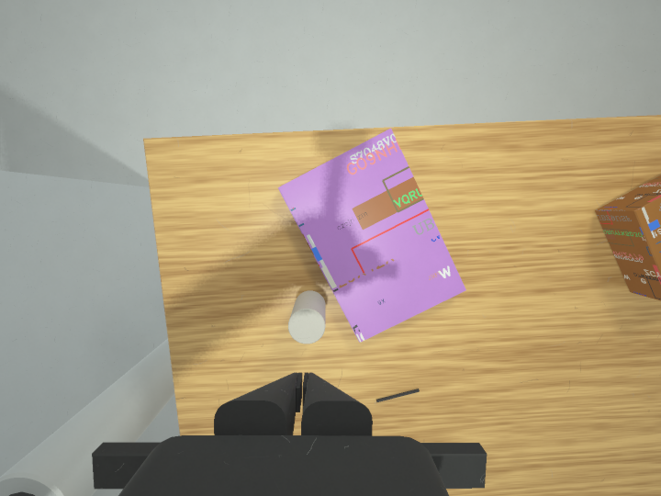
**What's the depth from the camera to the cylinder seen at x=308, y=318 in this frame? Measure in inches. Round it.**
10 inches

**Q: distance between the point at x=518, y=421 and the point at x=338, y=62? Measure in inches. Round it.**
40 inches

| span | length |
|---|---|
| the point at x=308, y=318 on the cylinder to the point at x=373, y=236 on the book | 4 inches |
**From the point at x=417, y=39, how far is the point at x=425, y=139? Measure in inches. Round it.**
34 inches

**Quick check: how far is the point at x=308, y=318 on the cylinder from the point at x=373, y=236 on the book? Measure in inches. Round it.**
4 inches

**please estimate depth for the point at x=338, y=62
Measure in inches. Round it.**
38 inches

